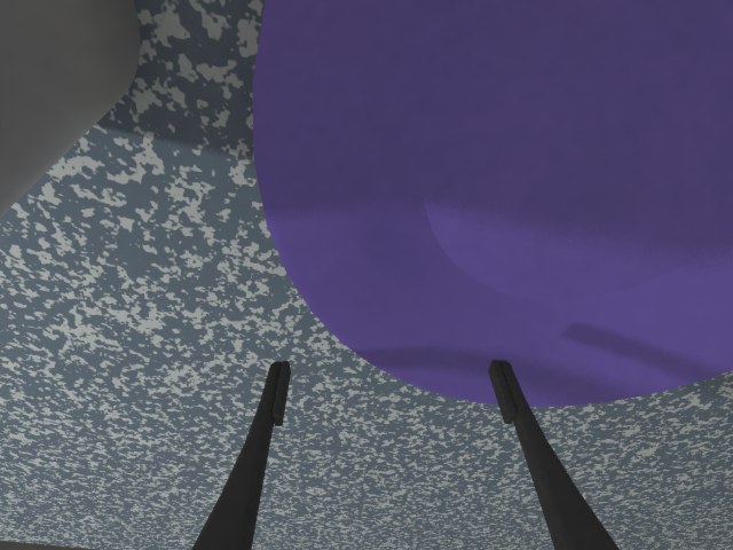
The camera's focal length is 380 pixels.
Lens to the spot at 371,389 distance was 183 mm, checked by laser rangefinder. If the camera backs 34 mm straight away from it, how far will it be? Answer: 217 mm.
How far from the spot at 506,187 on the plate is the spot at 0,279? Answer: 175 mm.
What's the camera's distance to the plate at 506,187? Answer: 111 mm.
